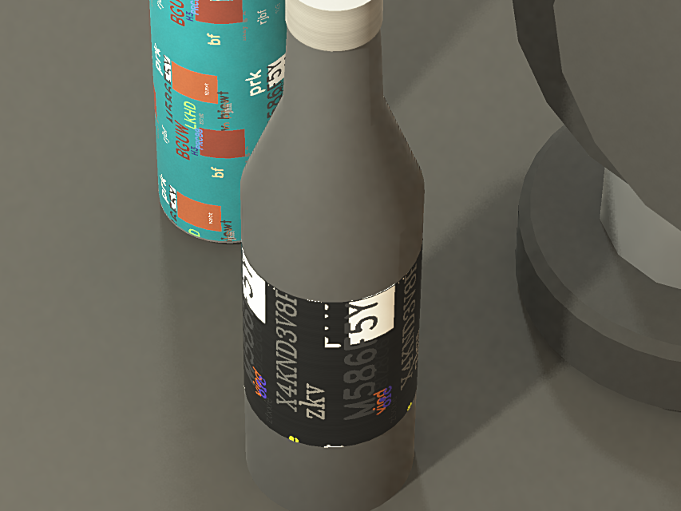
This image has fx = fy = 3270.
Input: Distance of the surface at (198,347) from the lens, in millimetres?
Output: 1195 millimetres
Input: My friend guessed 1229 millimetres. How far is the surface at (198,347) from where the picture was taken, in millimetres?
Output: 1195 millimetres
